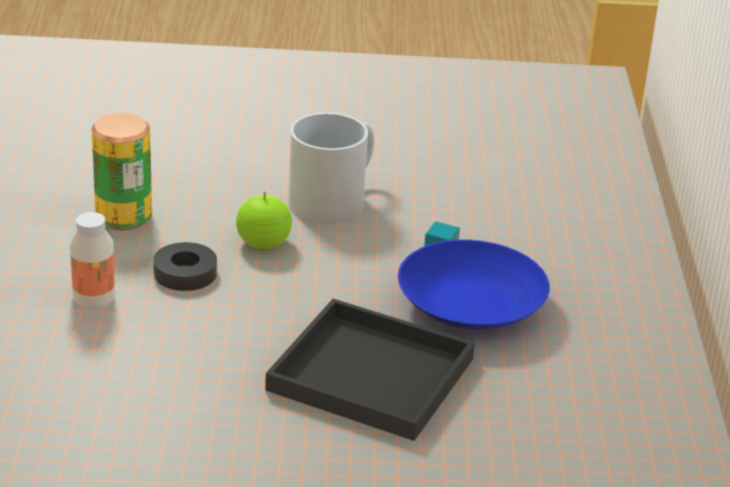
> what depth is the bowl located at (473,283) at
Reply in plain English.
5.9 ft or so.
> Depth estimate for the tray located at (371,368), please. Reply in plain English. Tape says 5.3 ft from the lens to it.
It's 5.3 ft away.
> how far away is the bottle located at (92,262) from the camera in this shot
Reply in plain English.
The depth is 5.4 ft.
